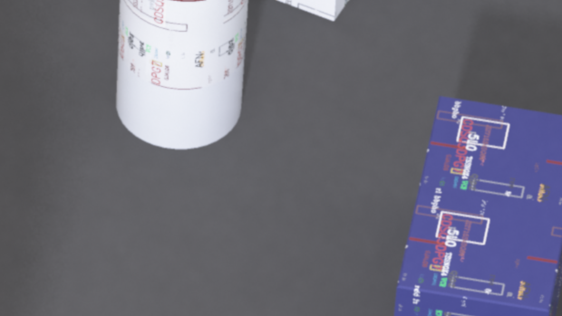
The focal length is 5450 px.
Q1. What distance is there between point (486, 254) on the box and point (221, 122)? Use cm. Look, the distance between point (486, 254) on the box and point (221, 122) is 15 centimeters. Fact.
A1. 15 cm.

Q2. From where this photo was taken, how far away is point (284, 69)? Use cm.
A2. Roughly 208 cm.

